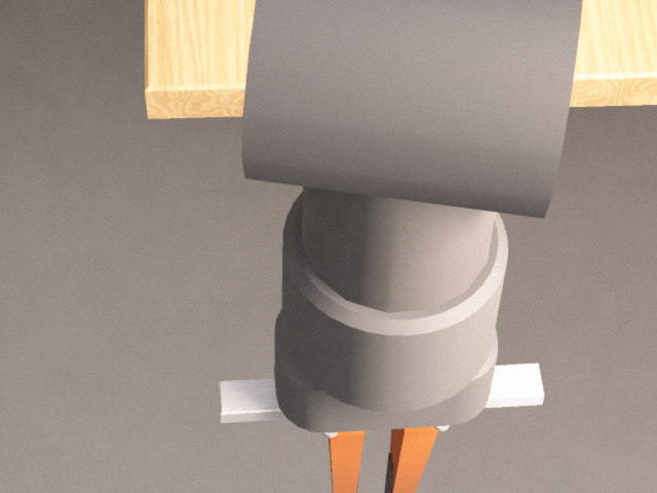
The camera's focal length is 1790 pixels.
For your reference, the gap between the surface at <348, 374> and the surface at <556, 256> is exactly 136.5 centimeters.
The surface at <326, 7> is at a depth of 50.3 centimeters.
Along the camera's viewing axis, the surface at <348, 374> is 61.7 centimeters out.
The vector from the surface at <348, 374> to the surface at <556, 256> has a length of 136.5 centimeters.
